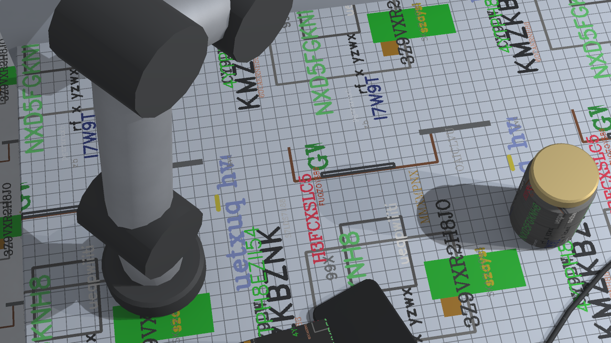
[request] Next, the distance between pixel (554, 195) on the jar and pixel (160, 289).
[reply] 40.3 centimetres
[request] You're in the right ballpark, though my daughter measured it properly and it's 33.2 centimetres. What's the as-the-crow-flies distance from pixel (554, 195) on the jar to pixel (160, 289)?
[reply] 33.2 centimetres
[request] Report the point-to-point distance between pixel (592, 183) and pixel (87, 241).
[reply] 43.4 centimetres
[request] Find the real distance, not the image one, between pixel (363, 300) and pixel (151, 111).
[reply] 32.1 centimetres
